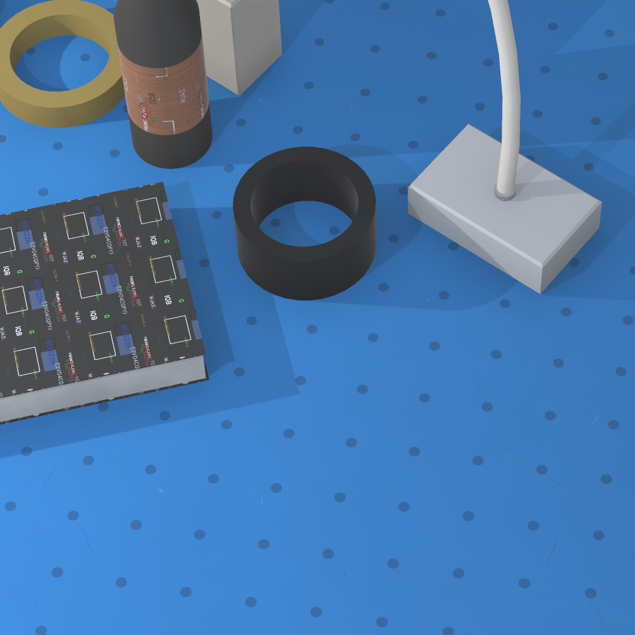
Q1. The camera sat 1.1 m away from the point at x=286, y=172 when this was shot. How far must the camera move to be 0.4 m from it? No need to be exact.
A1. 0.7 m

